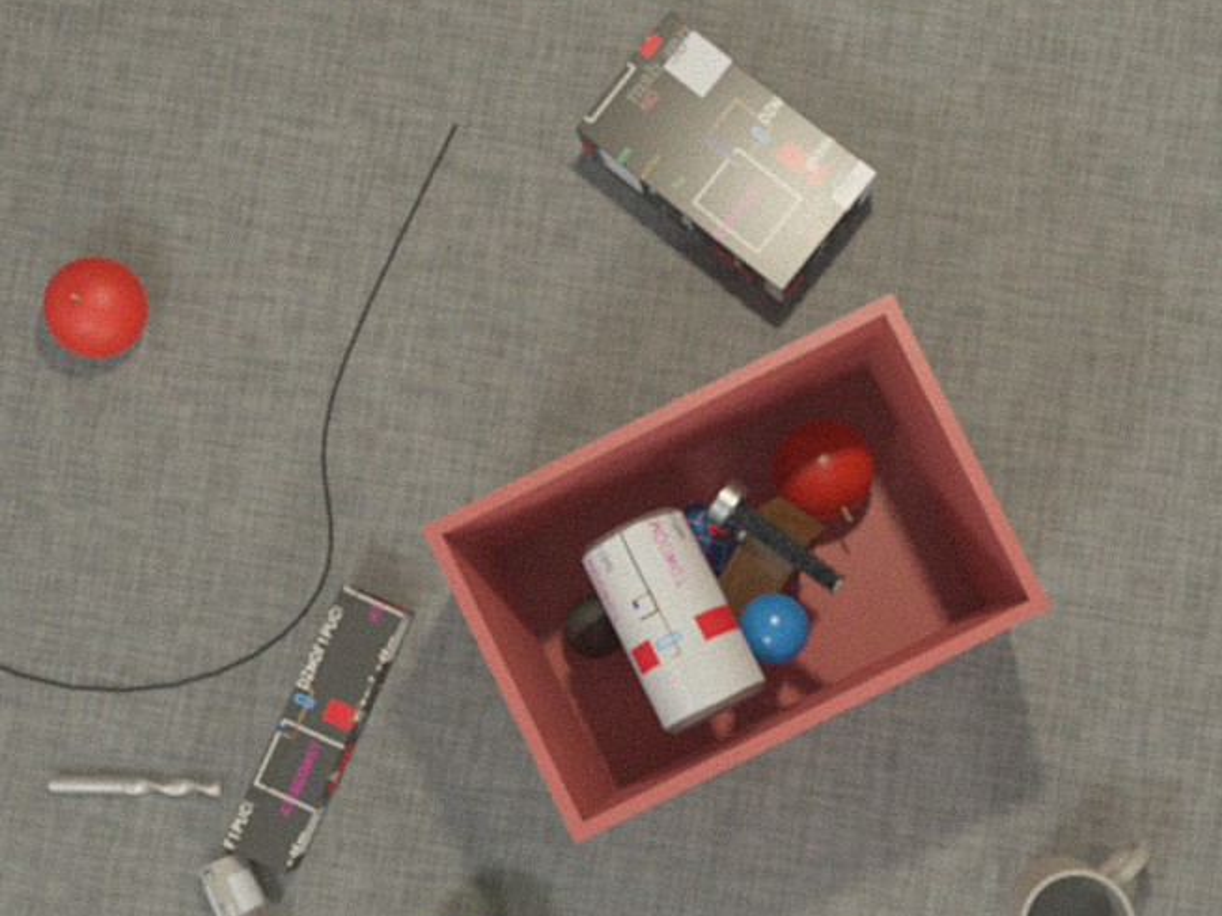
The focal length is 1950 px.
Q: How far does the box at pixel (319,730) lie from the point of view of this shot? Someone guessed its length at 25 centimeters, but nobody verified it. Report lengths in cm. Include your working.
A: Actual span ≈ 19.0 cm
Opposite edges: (259, 860), (379, 597)
Span in pixels = √((379 − 259)² + (860 − 597)²) = 289 px
Depth = focal length × actual span ÷ span in pixels = 1950 × 19.0 ÷ 289 = 128.2 cm
